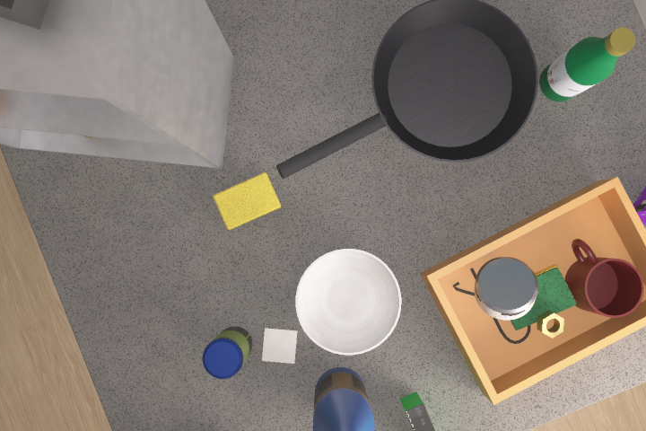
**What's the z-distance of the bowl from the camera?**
About 1.068 m.

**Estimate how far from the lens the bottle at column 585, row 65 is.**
About 0.921 m.

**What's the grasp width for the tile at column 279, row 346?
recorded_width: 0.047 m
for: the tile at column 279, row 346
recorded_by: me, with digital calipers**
0.047 m.

